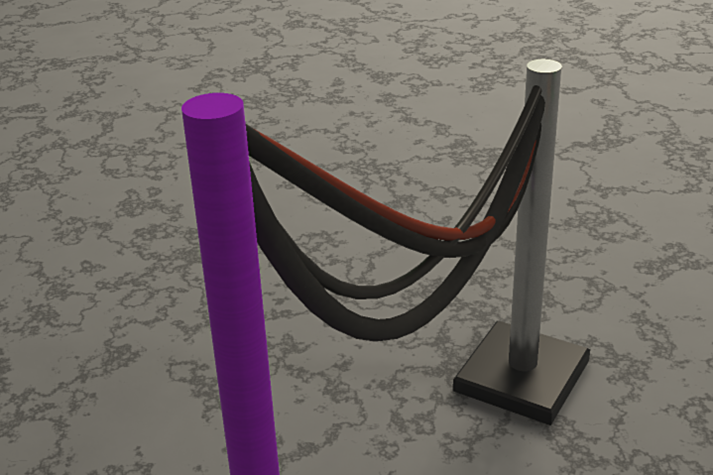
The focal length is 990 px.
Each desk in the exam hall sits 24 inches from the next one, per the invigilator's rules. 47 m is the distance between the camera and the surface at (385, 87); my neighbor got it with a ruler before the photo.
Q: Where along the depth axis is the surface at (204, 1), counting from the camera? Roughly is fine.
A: It's 58 inches away.
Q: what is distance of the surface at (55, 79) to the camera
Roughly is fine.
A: It's about 49 inches away.
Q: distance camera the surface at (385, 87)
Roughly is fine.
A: That 47 m doesn't fit this picture. I'd estimate 47 inches.
